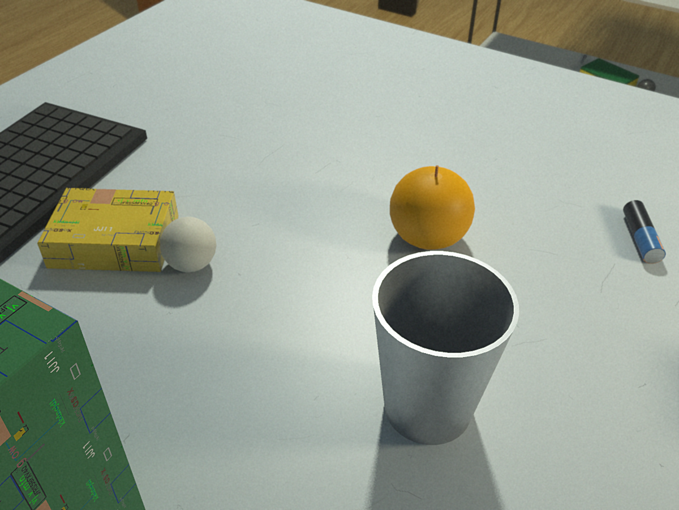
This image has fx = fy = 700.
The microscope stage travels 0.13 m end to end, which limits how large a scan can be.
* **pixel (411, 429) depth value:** 0.455 m
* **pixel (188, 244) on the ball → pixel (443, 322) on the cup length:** 0.211 m
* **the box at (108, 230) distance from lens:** 0.574 m
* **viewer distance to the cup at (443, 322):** 0.474 m
